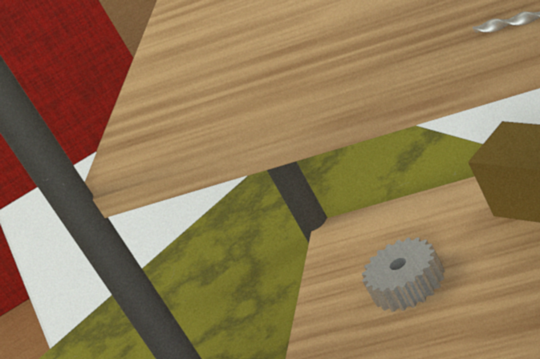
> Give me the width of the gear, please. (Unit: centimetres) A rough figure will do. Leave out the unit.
3
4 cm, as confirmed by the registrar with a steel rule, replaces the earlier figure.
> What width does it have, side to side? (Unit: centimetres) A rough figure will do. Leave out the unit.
4
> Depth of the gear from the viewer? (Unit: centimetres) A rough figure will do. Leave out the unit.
80
